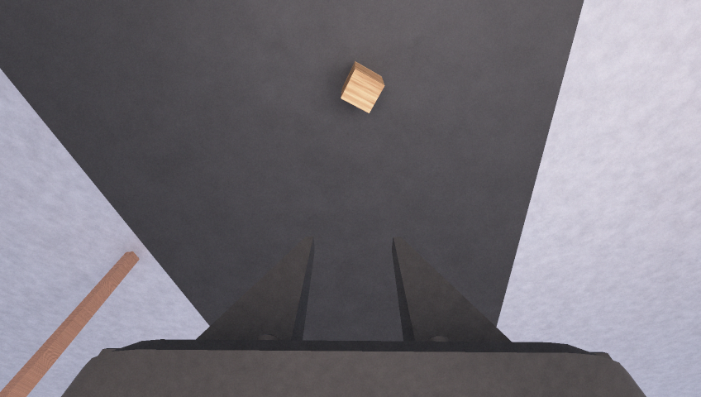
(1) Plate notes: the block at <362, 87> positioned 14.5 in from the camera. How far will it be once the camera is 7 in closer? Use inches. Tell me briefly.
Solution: It works out to 7.5 in.
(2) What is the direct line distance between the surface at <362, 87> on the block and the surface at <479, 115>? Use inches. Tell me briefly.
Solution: Straight line: 8 in.
